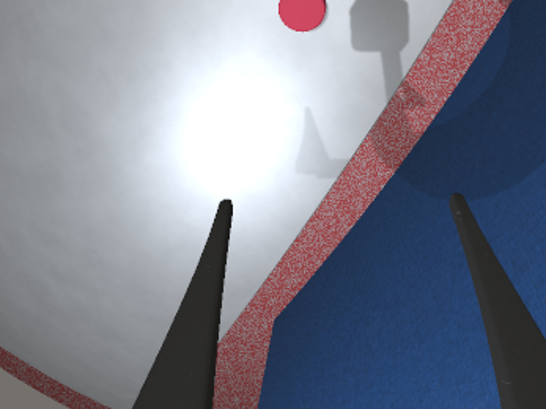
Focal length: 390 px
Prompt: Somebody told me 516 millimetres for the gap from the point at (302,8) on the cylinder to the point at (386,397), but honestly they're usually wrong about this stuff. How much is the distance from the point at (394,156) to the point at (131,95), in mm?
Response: 845 millimetres

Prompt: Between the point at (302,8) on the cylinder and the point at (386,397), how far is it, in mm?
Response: 685 millimetres

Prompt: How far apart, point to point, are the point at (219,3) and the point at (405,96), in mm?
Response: 760 millimetres

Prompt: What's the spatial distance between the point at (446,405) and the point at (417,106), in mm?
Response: 747 millimetres

